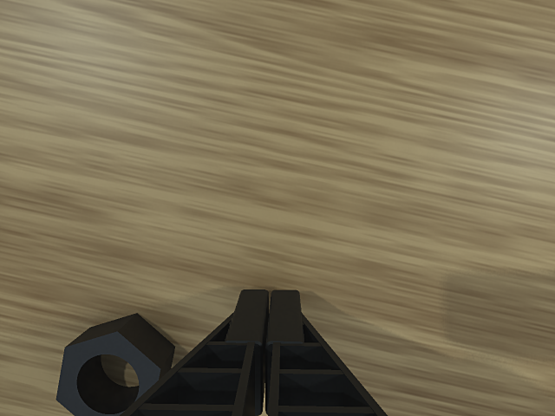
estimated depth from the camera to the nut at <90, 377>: 142 millimetres
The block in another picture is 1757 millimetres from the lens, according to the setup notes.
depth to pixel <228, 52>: 138 millimetres
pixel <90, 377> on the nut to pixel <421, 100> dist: 148 millimetres
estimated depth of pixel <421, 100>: 137 millimetres
